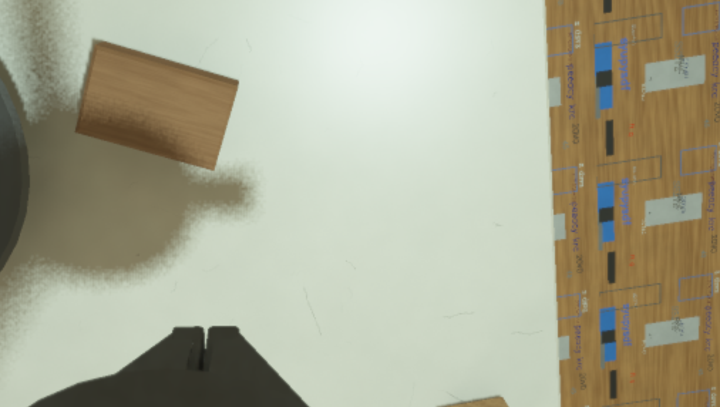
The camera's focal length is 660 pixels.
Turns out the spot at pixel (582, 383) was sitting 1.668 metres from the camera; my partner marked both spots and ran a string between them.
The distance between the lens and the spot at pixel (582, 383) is 1.668 metres.
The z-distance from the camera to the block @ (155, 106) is 0.282 metres.
